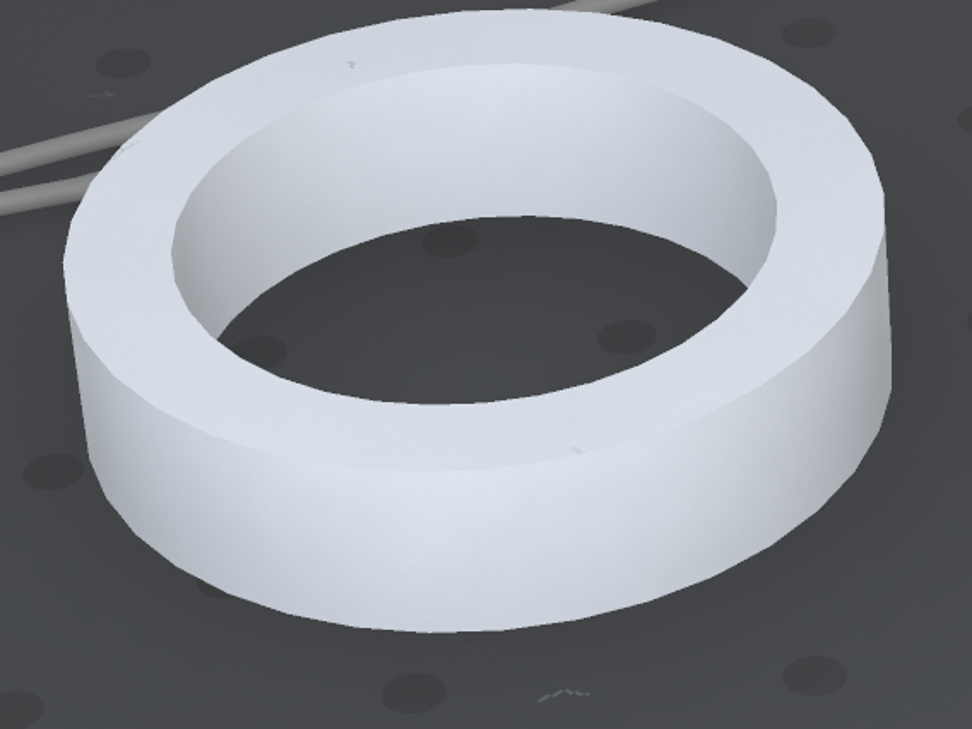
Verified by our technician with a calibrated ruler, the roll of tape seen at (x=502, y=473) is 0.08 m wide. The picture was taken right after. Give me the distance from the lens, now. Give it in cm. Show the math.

Physical size = 8.0 cm (given)
Opposite edges: (77, 371), (887, 270)
Size in pixels = sqrt((887 - 77)**2 + (371 - 270)**2) = 816 px
Focal length ~ 5930 px
Distance from the camera = focal length * physical size / size in pixels = 5930 * 8.0 / 816 = 58.1 cm
